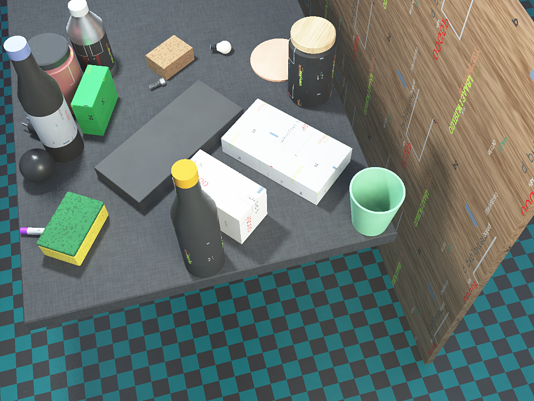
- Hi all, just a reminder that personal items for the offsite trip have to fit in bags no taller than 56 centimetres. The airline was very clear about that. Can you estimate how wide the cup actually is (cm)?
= 7.8
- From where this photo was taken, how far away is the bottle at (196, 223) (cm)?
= 76.4
